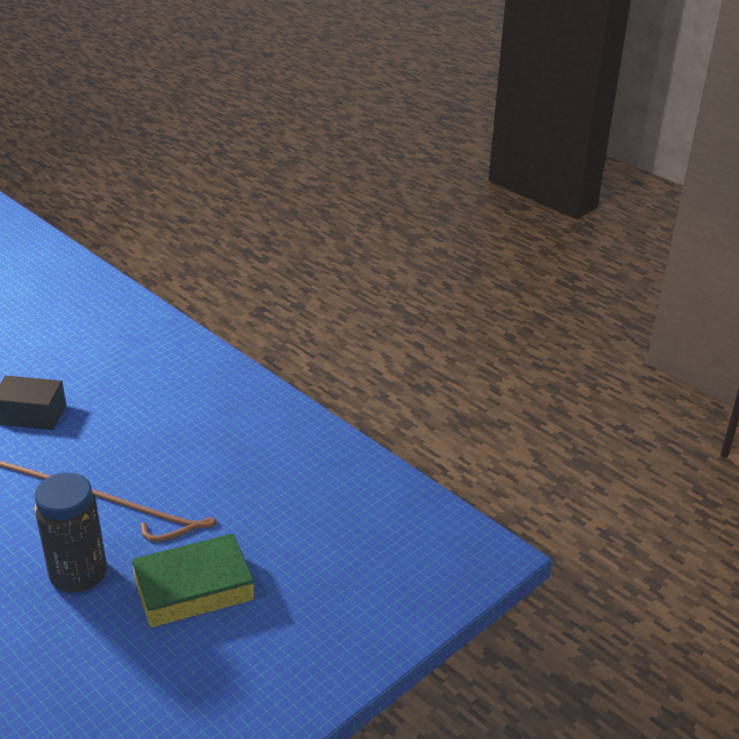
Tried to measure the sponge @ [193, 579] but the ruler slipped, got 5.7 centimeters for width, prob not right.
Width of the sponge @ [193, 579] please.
Approximately 7.5 centimeters
